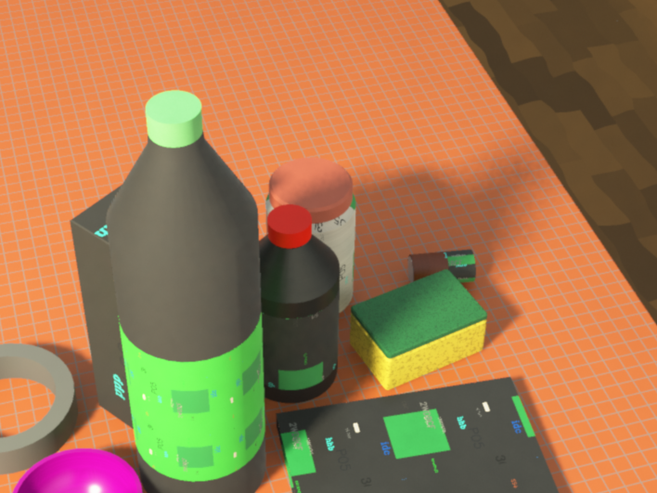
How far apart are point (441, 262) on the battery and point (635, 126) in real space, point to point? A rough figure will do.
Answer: 144 cm
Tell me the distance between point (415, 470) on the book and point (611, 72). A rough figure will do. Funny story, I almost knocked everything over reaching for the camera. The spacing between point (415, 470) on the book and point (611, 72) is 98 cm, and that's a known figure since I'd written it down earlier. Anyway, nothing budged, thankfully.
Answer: 98 cm
